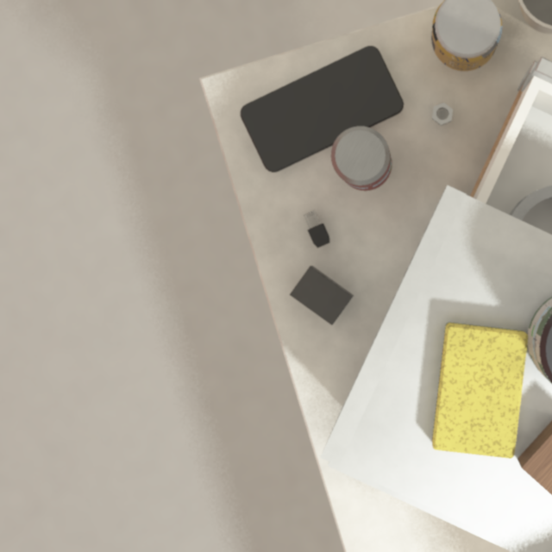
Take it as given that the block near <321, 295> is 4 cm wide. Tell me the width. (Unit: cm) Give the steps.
Physical size ~ 4.0 cm (from the question)
No estimate is needed, so the answer is 4.0 cm.
